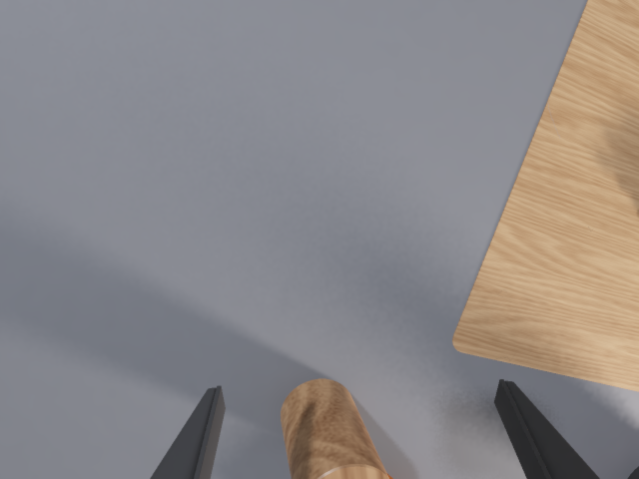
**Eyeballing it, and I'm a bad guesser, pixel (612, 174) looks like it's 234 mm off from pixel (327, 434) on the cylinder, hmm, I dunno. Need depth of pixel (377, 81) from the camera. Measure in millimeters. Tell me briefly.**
Maybe 208 mm.

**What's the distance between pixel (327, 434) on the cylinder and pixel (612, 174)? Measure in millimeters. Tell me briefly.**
Straight line: 209 mm.

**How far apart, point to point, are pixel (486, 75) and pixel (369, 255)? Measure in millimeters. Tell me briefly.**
~107 mm

